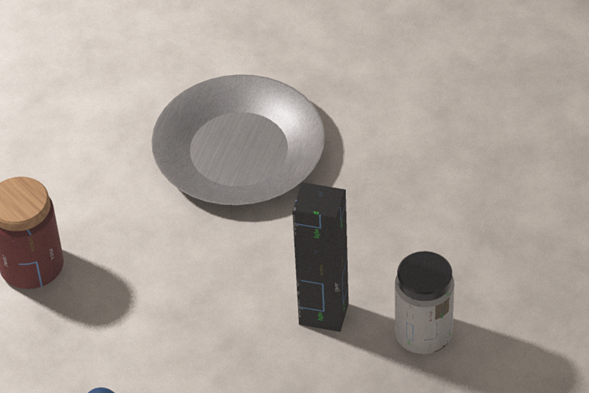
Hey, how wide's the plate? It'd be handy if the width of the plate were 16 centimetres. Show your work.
Depth ~ 240.3 cm
Endpoints: (151, 139), (324, 139)
Apparent span = 324 - 151 = 173 px
Focal length ~ 2160 px
Physical span = depth * apparent span / focal length = 240.3 * 173 / 2160 = 19.2 cm
